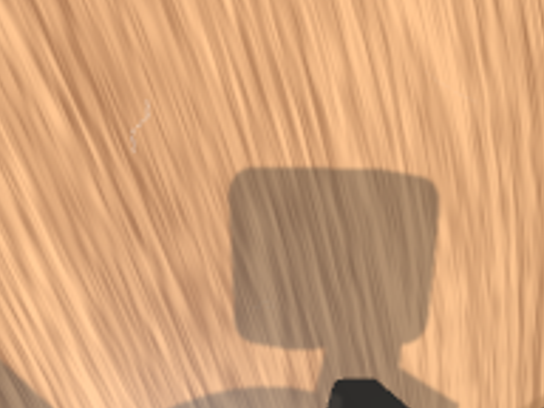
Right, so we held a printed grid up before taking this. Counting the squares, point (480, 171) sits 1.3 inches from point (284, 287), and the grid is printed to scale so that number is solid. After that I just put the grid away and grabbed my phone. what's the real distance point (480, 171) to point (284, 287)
It comes to 1.3 inches.
